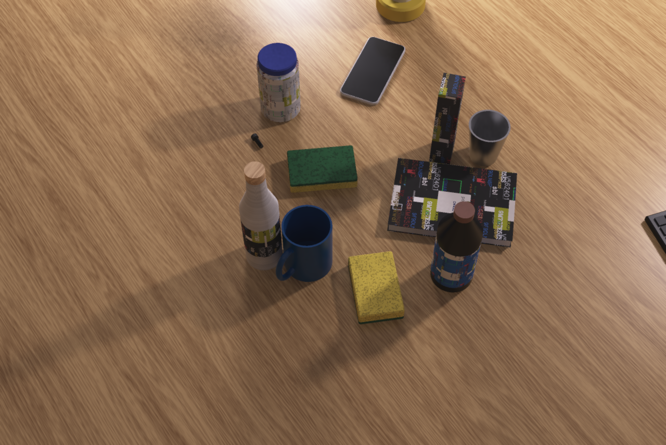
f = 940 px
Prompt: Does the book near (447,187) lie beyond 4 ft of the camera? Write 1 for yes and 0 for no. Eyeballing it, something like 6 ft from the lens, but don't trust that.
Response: 1

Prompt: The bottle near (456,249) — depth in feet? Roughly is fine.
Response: 5 ft

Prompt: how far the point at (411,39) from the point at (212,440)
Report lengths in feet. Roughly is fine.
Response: 3 ft

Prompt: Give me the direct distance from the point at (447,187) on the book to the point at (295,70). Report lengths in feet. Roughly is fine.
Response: 1 ft

